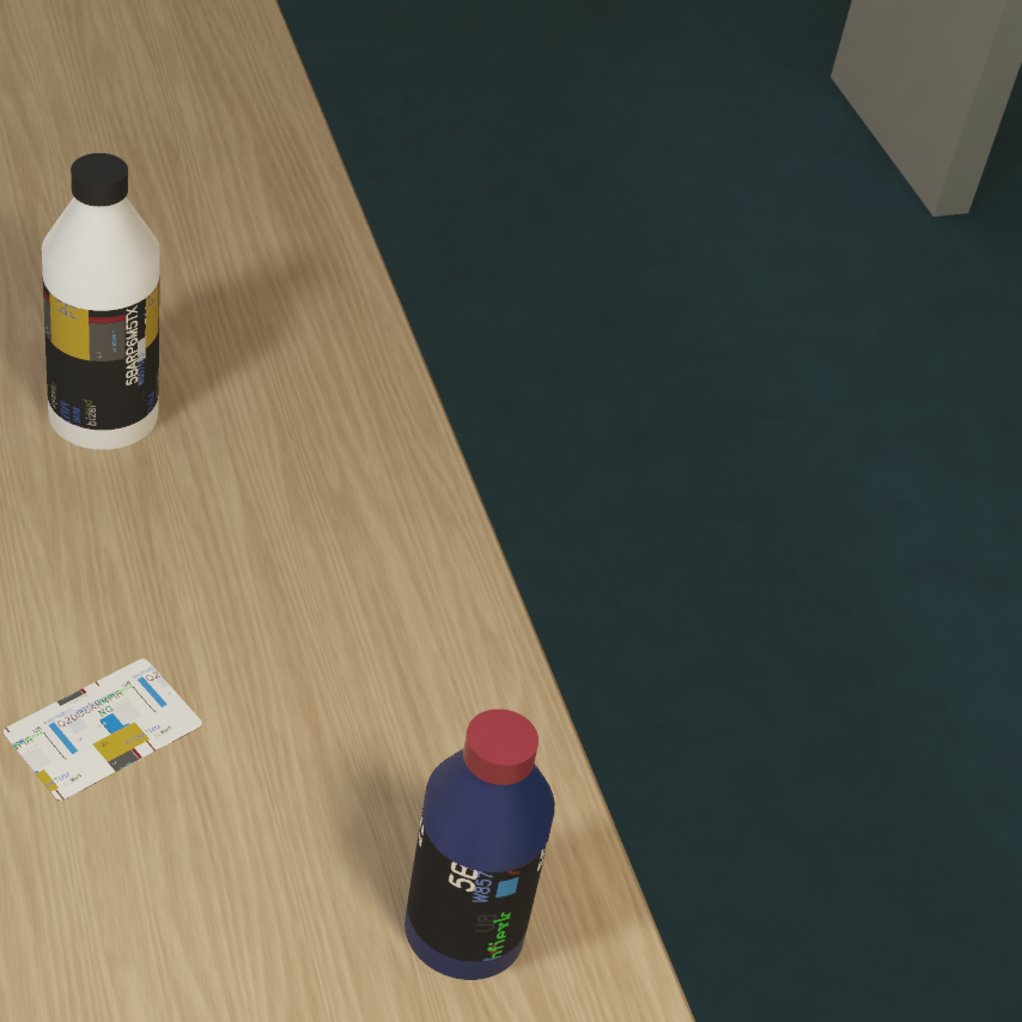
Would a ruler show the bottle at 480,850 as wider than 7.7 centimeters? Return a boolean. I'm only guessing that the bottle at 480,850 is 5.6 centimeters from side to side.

False.

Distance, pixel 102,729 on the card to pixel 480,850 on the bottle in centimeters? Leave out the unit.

23.8

